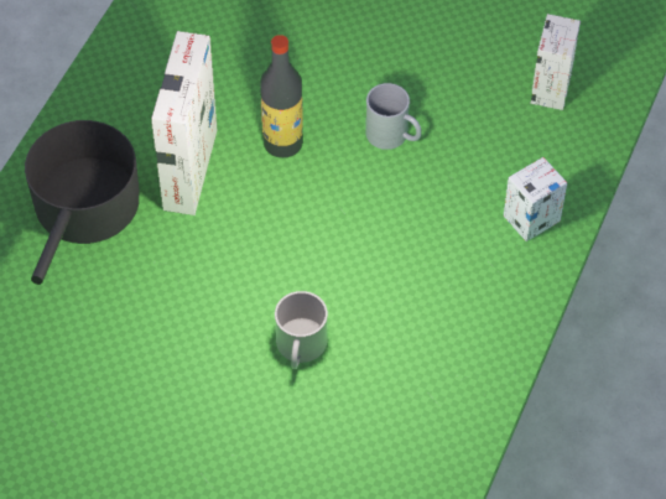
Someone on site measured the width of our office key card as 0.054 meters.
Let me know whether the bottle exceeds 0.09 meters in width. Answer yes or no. no
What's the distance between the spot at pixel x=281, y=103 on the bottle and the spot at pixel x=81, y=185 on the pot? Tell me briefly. Roughly 0.42 meters in a straight line.
